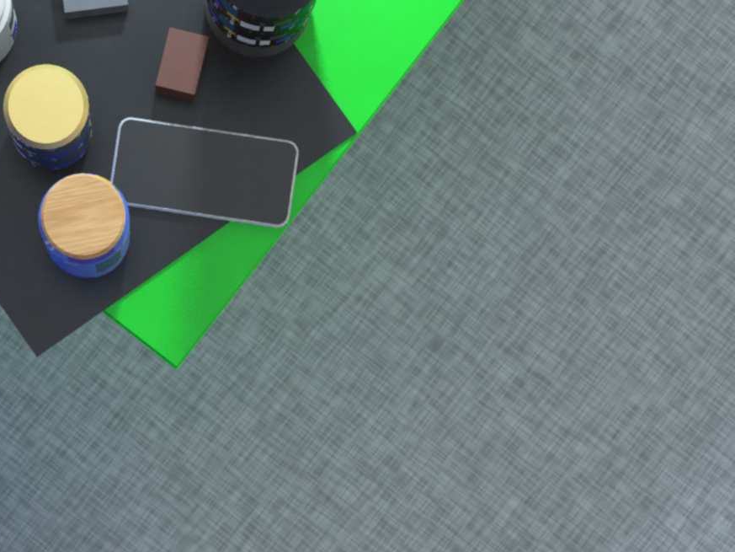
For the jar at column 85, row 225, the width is 0.07 meters.
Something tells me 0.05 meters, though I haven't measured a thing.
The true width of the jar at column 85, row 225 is 0.07 meters.
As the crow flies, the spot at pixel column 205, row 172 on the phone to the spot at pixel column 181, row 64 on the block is 0.09 meters.
